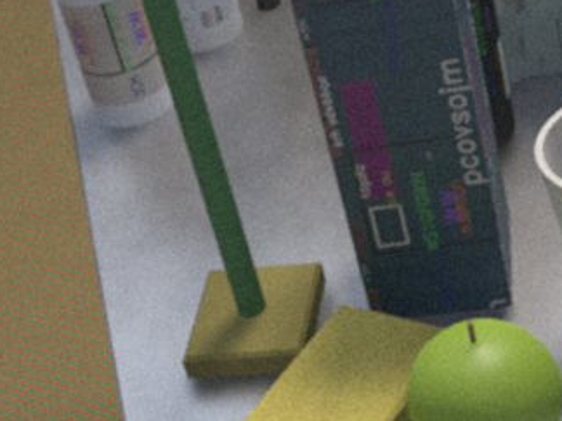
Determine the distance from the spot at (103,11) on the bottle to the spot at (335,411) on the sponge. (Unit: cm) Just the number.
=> 32.9
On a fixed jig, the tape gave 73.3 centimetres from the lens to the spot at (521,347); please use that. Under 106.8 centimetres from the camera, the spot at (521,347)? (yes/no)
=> Yes
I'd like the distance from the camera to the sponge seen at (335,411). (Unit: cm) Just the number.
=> 77.3
